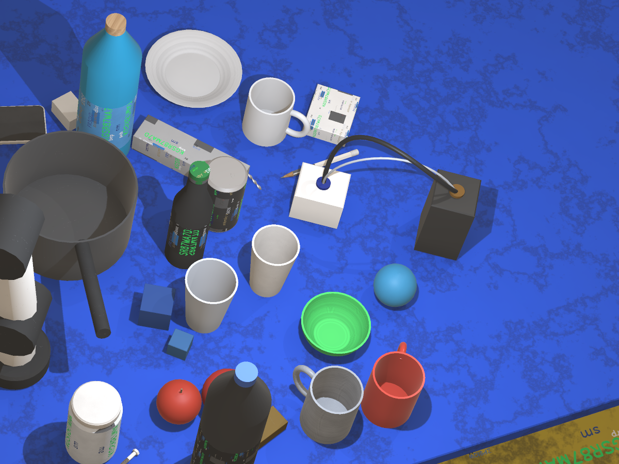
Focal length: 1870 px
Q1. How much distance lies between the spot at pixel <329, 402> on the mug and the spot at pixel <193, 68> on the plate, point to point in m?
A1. around 0.64m

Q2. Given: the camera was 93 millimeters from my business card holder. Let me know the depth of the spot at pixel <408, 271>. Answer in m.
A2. around 2.86m

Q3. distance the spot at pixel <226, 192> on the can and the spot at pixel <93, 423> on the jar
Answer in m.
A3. around 0.44m

